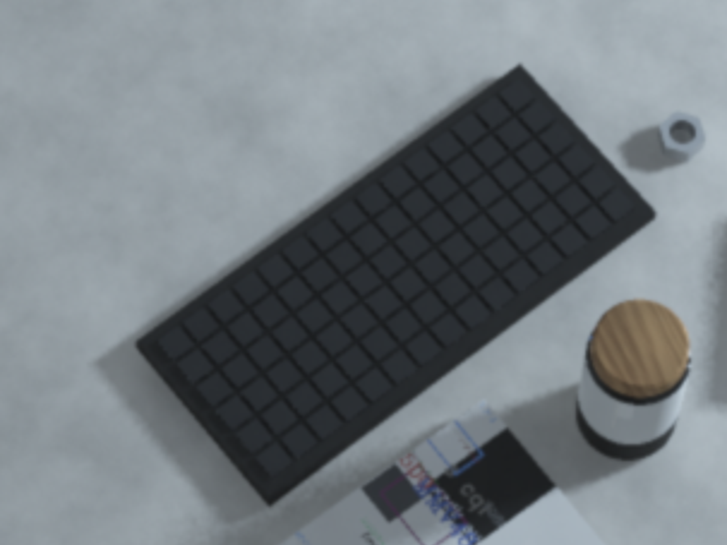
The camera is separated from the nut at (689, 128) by 2.26 metres.
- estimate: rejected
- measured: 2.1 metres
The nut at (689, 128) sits 2.1 metres from the camera.
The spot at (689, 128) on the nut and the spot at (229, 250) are 0.28 metres apart.
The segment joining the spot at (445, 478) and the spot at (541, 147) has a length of 0.21 metres.
